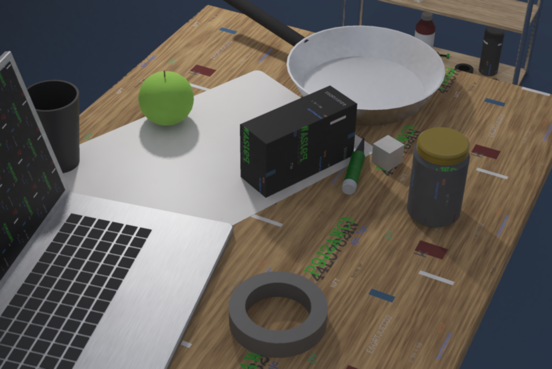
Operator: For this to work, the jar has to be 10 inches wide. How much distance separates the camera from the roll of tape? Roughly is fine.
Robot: 43 inches
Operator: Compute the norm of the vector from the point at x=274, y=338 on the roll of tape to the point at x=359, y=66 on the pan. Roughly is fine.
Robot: 24 inches
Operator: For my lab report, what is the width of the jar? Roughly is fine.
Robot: 3 inches
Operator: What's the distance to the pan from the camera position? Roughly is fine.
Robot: 62 inches
